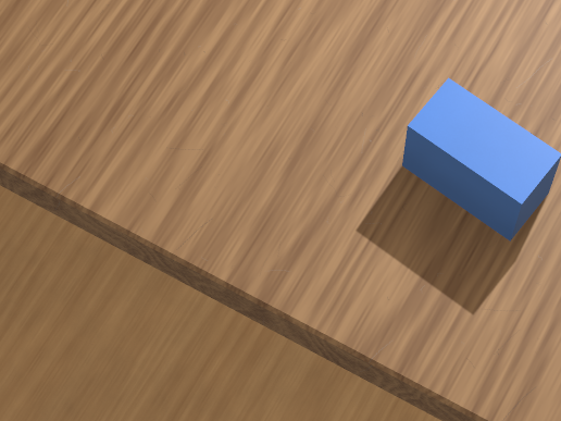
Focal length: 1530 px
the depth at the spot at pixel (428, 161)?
72.9 centimeters
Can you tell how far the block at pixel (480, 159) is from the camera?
70.7 centimeters
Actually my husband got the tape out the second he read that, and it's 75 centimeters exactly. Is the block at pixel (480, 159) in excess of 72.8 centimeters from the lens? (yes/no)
yes
